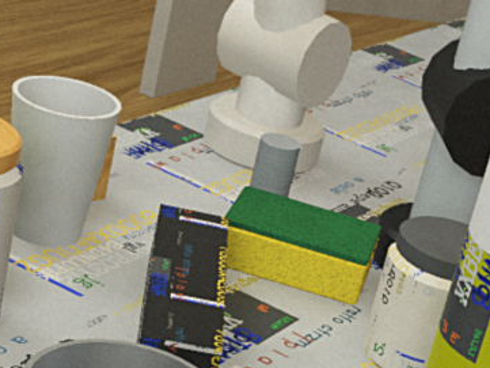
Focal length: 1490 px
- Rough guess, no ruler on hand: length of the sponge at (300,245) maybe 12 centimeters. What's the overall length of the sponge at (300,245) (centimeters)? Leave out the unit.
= 10
